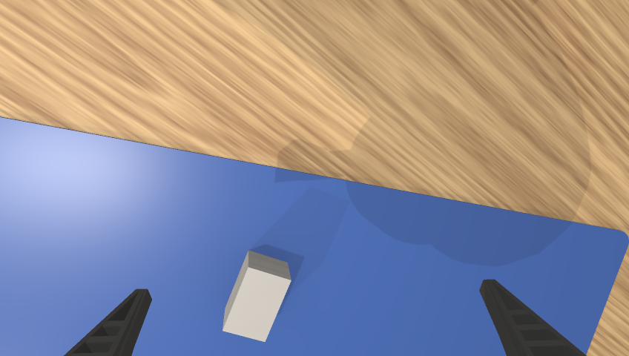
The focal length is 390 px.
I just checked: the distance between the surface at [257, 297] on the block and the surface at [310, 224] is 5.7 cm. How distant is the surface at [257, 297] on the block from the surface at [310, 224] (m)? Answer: It comes to 0.057 metres.
